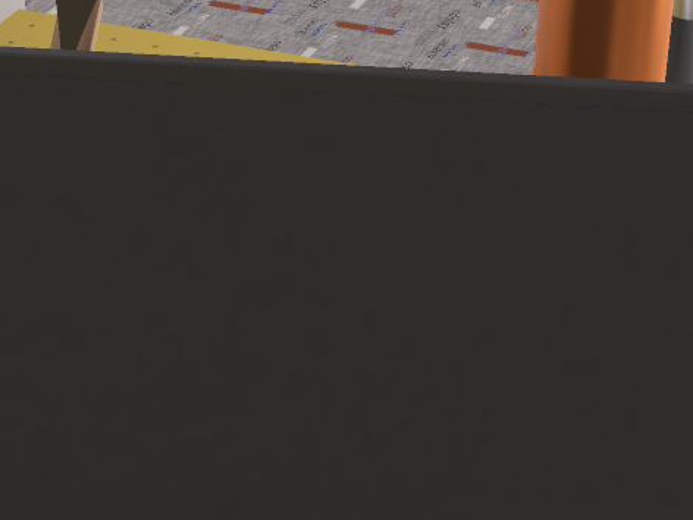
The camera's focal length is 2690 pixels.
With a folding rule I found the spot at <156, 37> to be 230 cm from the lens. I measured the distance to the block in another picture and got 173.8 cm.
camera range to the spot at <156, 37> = 230 cm
